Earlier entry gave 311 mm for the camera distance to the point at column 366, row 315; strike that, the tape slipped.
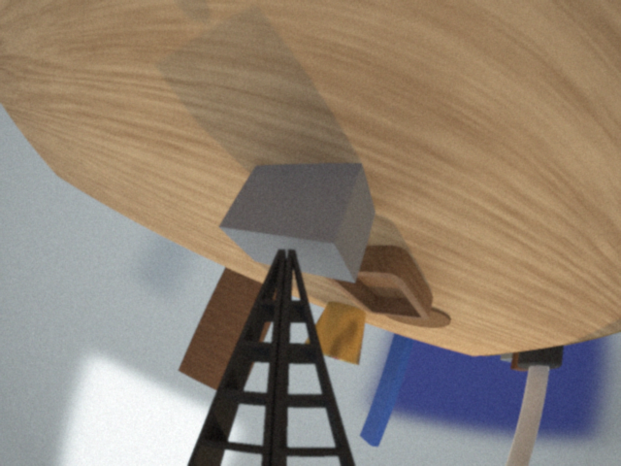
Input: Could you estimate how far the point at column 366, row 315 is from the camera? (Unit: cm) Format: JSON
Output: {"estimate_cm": 37.1}
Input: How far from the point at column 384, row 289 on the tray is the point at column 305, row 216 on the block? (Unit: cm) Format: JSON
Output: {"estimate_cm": 16.4}
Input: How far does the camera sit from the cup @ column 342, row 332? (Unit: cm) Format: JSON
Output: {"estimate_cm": 32.6}
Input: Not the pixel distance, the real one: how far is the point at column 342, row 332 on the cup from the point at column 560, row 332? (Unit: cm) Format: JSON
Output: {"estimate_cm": 29}
